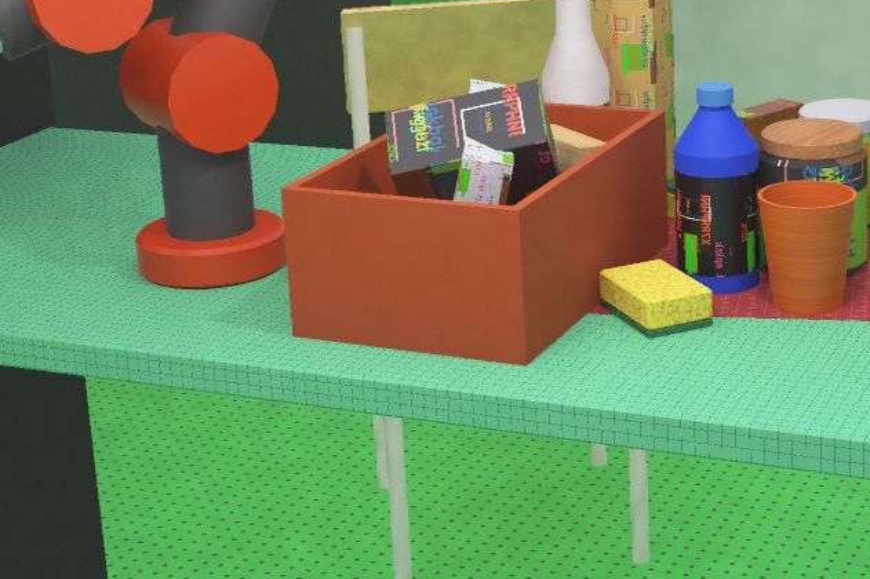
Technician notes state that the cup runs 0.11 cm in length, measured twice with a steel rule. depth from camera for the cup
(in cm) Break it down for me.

0.11 cm can't be right, so I'll go by the picture.
True size ≈ 11.0 cm
Endpoints: (807, 181), (807, 315)
Size in the image = 315 − 181 = 134 px
Focal length ≈ 1960 px
Distance = focal length × true size / size in the image = 1960 × 11.0 / 134 = 160.9 cm
